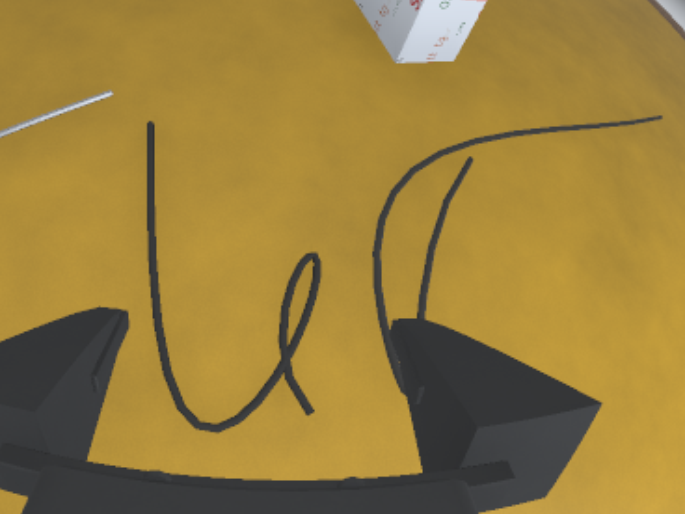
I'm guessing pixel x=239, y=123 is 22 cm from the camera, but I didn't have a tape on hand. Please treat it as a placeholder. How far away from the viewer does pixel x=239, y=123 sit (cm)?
approximately 20 cm
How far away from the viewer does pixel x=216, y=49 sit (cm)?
approximately 22 cm
